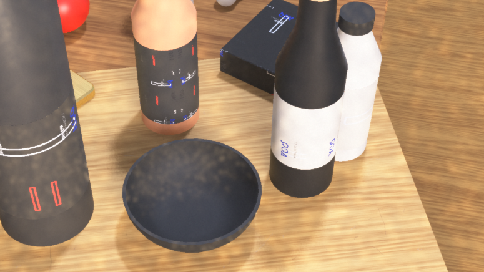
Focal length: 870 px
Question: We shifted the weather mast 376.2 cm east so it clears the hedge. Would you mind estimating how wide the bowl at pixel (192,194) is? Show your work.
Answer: Depth ≈ 76.9 cm
Edge pixels: (122, 195), (261, 195)
Size in pixels = 261 - 122 = 139 px
True size = depth * size in pixels / focal length = 76.9 * 139 / 870 = 12.3 cm
